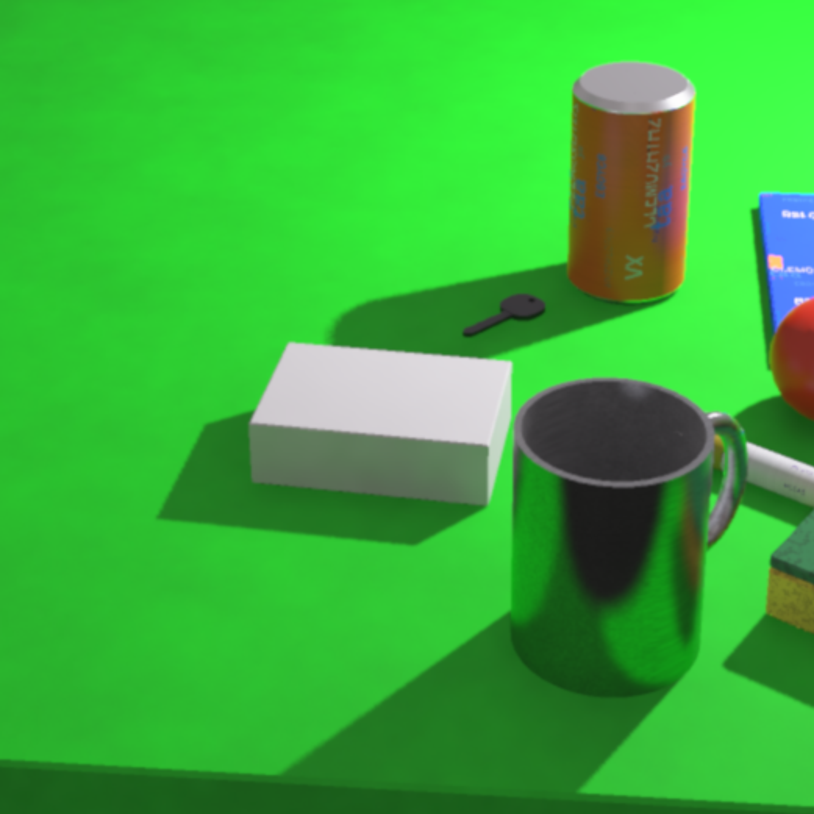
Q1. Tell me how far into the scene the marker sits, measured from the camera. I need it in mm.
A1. 874 mm.

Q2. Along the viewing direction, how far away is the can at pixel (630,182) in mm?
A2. Looks like 1016 mm.

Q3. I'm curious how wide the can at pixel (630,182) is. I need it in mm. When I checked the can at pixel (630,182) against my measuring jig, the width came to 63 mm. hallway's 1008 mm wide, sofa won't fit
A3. 63 mm, going by the figure you gave.

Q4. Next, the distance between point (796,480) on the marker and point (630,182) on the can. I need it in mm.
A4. It comes to 206 mm.

